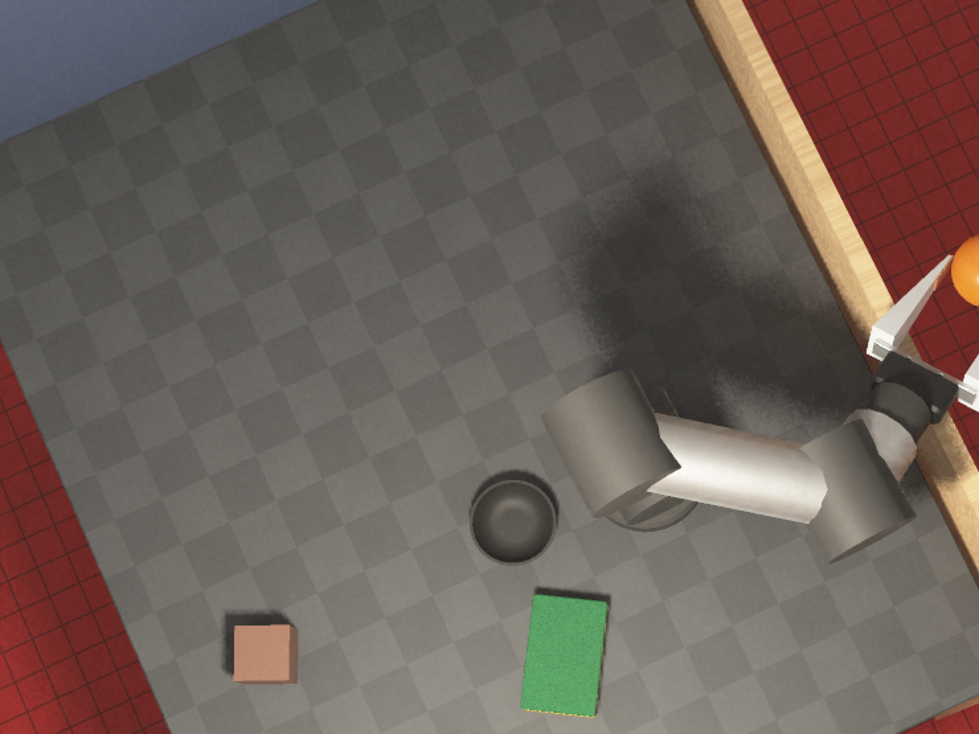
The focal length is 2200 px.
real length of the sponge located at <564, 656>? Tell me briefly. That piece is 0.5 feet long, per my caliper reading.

It's 0.5 feet.

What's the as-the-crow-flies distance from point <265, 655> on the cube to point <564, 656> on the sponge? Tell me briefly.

I get 1.3 feet.

